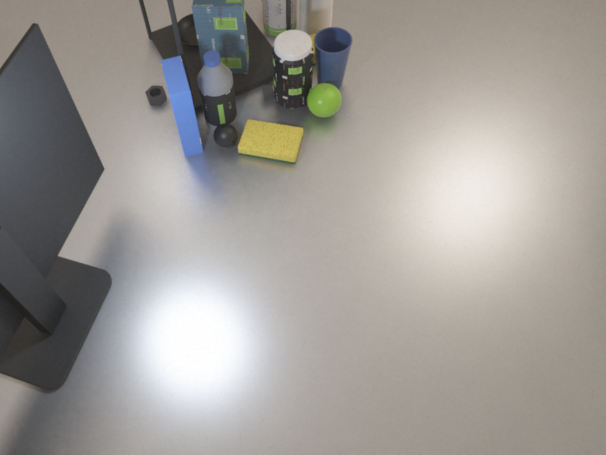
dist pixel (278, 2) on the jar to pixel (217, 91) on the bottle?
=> I get 283 mm.
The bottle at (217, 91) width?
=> Around 64 mm across.
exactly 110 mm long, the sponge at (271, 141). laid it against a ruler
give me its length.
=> It's 110 mm long.
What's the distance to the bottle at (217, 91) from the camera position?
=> 1061 mm from the camera.
